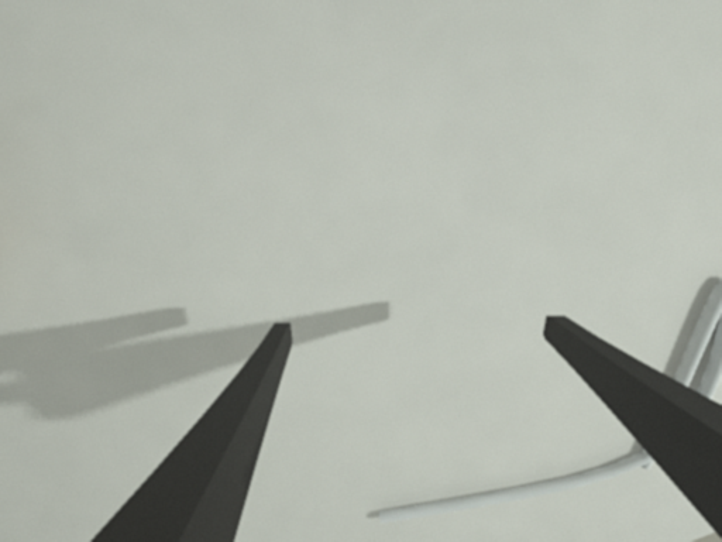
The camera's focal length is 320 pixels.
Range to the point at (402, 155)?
14.8 centimeters

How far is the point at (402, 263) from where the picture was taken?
16.5 centimeters

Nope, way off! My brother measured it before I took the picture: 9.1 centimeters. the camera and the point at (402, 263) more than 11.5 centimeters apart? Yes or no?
no

